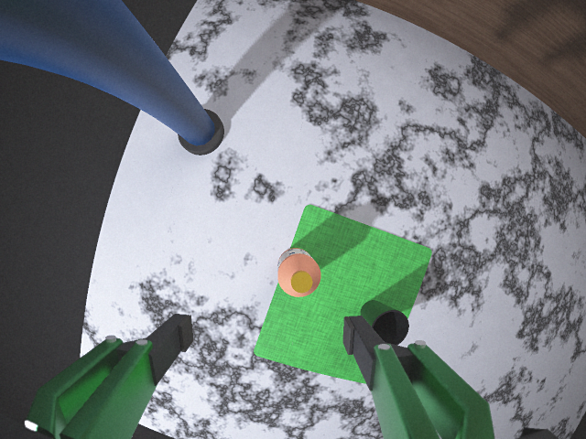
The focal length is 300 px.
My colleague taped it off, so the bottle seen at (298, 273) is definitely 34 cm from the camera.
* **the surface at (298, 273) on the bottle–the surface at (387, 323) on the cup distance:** 20.6 cm
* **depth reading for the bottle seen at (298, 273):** 34 cm
